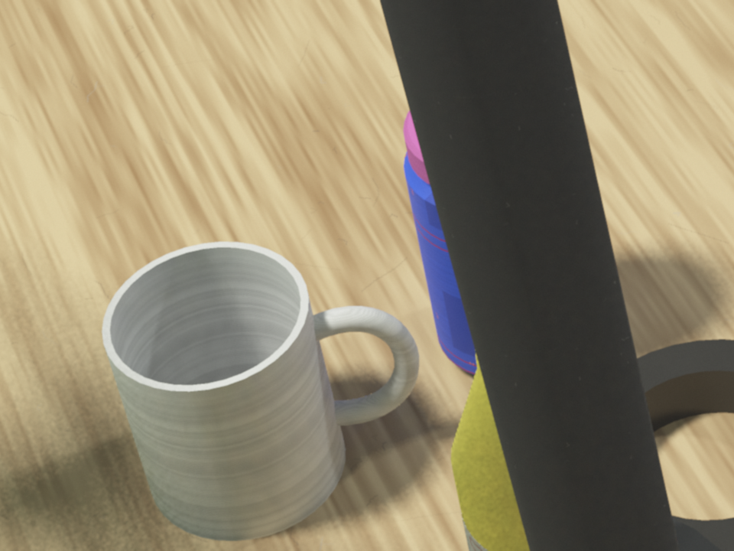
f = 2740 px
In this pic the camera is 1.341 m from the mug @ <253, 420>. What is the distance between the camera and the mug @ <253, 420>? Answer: The camera is 1.341 m from the mug @ <253, 420>.
